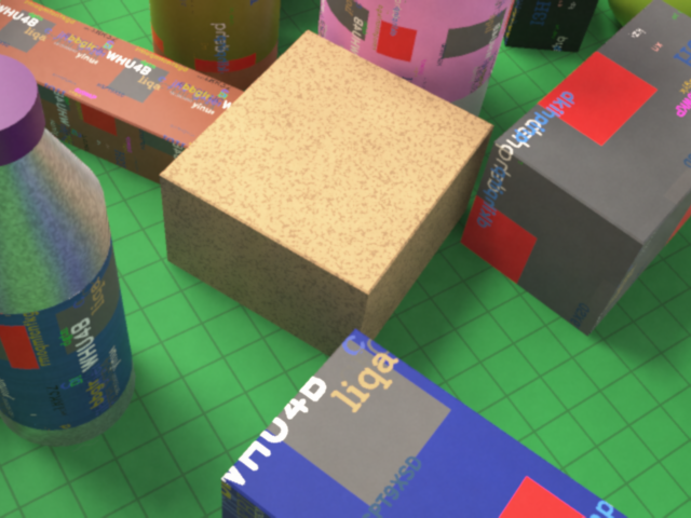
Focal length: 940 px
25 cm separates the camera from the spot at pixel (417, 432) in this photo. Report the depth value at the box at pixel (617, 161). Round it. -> 31 cm.
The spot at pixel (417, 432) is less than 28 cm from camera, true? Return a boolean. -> True
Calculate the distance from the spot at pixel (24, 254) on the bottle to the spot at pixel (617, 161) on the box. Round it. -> 19 cm.
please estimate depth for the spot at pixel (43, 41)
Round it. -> 35 cm.
